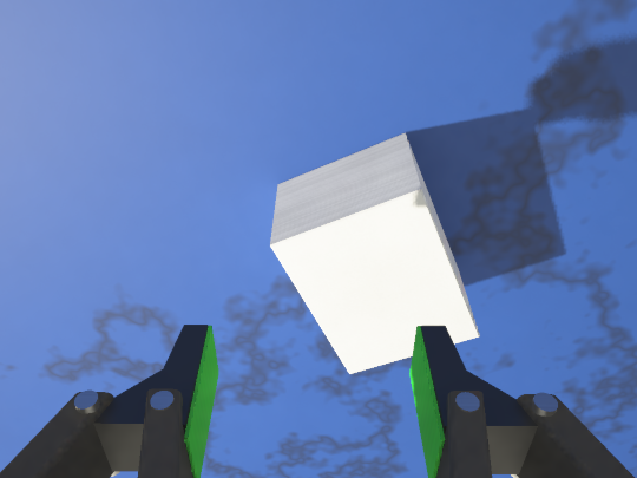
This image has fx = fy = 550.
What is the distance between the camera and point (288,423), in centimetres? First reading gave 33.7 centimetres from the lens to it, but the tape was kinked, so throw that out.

31.4 centimetres

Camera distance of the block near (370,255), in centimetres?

19 centimetres

